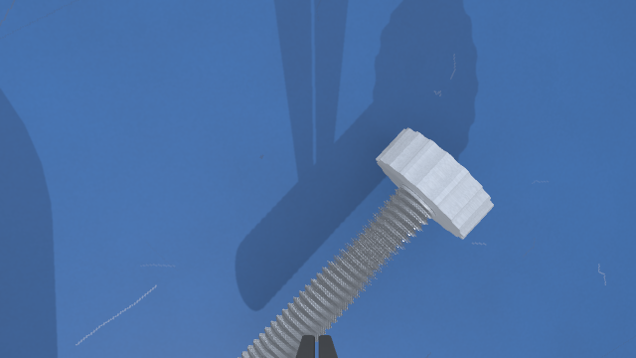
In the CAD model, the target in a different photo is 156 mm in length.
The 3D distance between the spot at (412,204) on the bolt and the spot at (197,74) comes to 52 mm.
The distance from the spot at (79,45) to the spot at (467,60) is 82 mm.
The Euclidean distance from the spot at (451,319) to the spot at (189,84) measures 80 mm.
